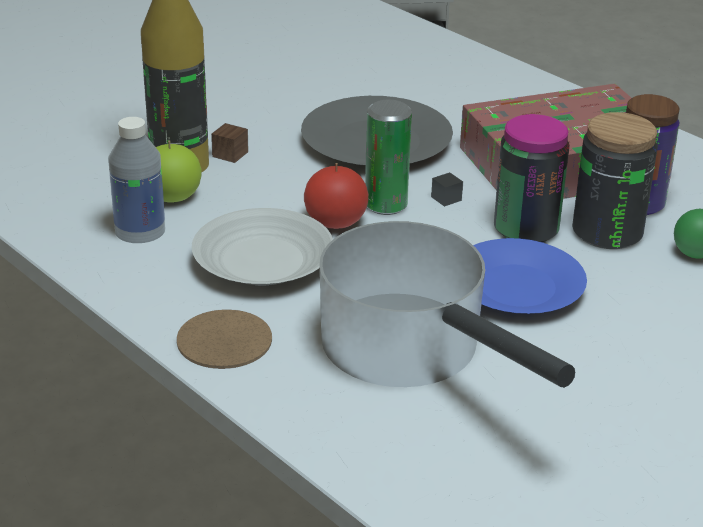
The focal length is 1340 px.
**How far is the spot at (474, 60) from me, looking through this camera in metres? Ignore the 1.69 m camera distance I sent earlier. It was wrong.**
2.02 m

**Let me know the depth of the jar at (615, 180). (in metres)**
1.53 m

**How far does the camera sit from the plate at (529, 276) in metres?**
1.53 m

